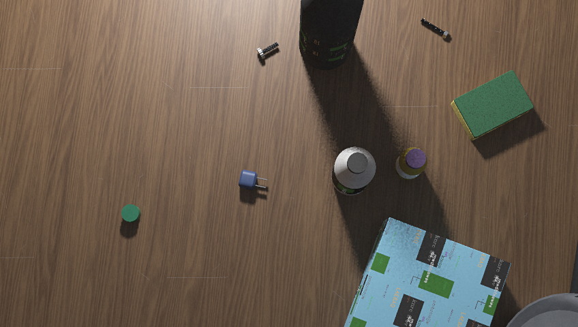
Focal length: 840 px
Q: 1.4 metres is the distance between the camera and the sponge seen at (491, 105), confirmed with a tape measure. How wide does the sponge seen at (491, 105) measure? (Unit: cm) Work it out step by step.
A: Distance ≈ 140.0 cm (given)
Edges: (482, 85), (502, 125)
Apparent span = √((502 − 482)² + (125 − 85)²) = 45 px
True span = distance × apparent span ÷ focal length = 140.0 × 45 ÷ 840 = 7.5 cm
